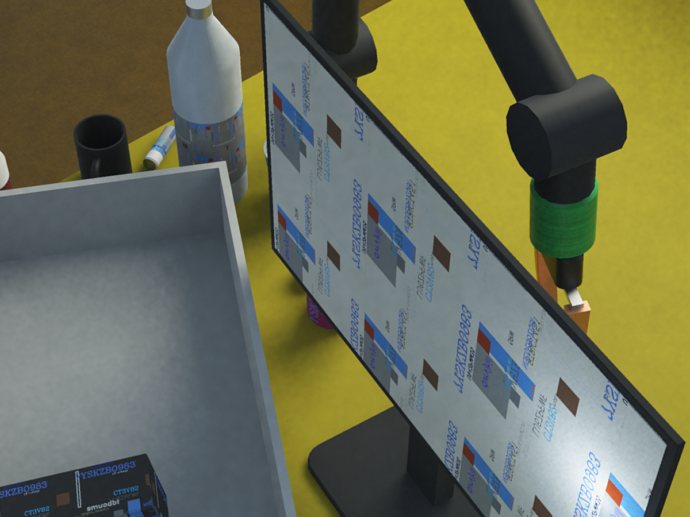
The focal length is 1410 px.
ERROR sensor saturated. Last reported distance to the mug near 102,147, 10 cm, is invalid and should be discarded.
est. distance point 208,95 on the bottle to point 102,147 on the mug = 25 cm
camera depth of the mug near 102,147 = 188 cm
